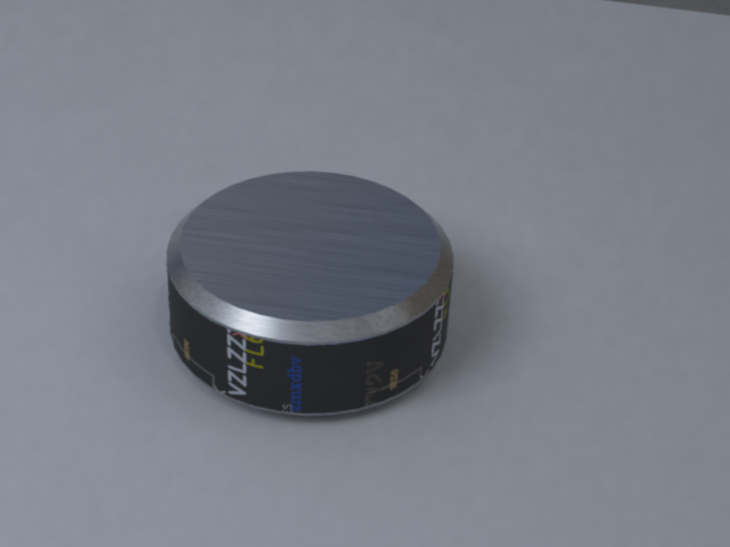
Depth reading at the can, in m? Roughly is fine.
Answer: 0.39 m
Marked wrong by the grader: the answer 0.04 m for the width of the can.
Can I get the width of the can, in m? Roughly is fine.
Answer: 0.08 m
